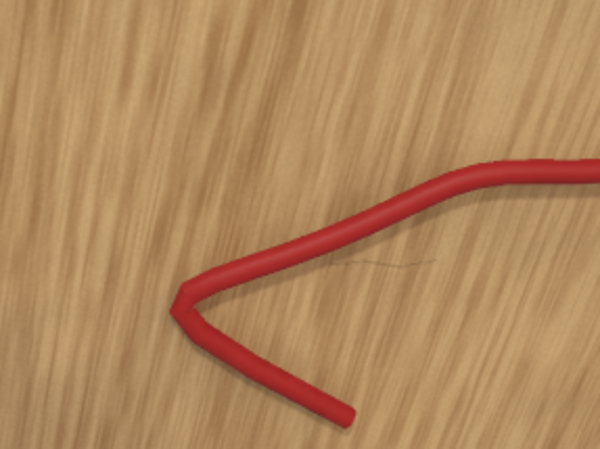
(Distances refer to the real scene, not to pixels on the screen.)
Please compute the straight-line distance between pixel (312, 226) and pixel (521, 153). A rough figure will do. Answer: From pixel (312, 226) to pixel (521, 153) it is 0.04 meters.
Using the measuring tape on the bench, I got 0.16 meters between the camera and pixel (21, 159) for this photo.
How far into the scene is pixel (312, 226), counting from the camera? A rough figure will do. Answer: Measured from the camera, pixel (312, 226) is 0.18 meters away.
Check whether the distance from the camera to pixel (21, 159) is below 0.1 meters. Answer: no
